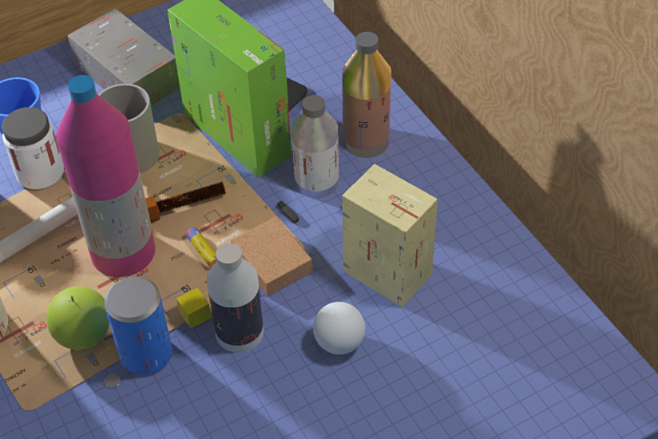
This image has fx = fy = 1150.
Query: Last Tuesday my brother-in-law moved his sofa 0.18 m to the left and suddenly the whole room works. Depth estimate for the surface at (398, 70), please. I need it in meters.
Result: roughly 1.96 m
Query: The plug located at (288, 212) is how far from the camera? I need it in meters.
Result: roughly 1.57 m
